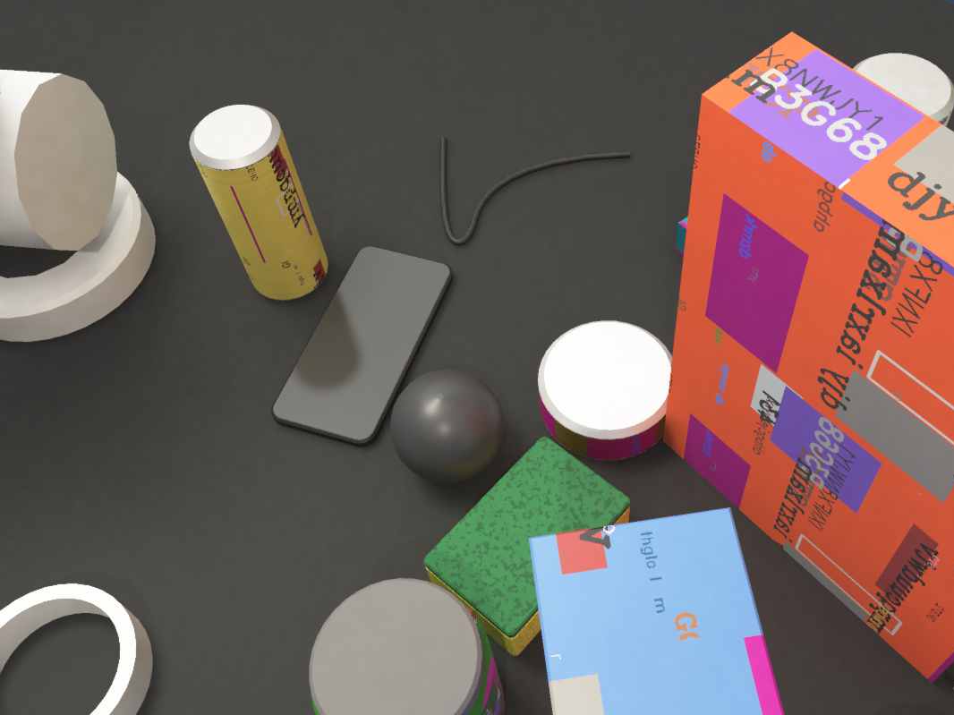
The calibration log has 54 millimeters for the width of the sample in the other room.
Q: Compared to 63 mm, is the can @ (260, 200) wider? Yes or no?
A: No.
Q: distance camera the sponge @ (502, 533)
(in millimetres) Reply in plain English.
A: About 551 mm.
